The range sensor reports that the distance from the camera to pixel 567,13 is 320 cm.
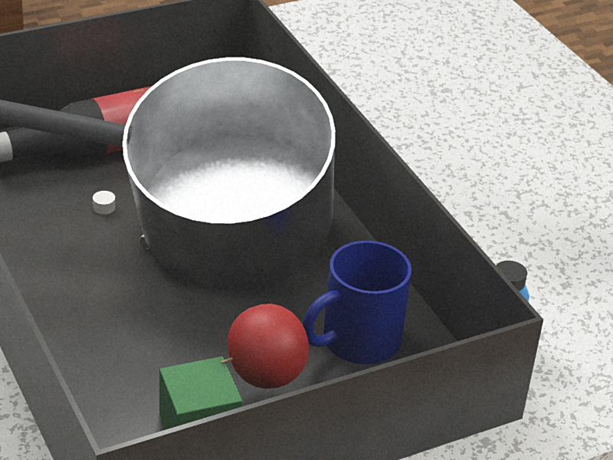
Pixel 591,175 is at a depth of 149 cm.
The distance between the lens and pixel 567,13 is 320 cm.
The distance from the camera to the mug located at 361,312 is 122 cm.
